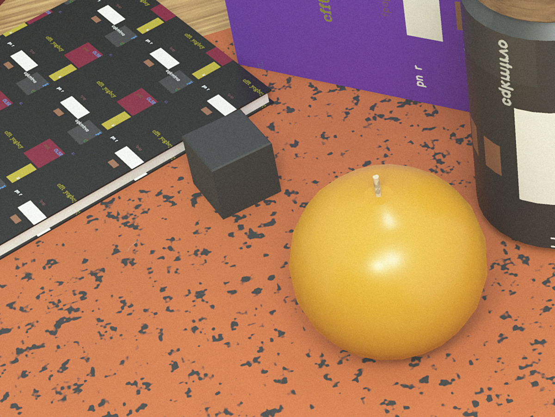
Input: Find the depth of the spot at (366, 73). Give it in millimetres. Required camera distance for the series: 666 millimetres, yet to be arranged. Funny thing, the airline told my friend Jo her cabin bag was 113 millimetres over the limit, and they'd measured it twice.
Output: 805
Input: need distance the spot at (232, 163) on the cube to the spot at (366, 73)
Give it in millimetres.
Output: 105
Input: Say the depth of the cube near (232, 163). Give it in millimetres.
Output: 741
